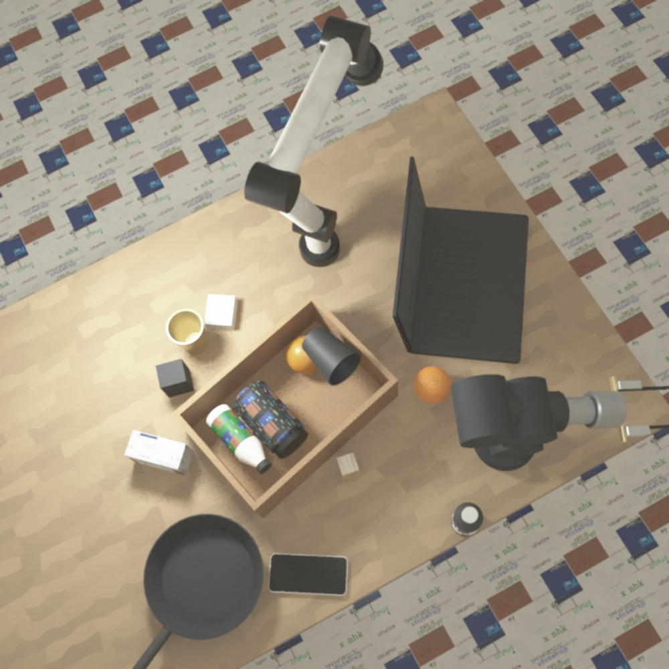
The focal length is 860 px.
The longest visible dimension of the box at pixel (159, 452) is 0.13m.
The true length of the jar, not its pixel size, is 0.16m.
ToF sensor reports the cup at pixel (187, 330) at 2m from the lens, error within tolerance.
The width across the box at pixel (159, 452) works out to 0.06m.
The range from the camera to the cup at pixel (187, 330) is 2m.
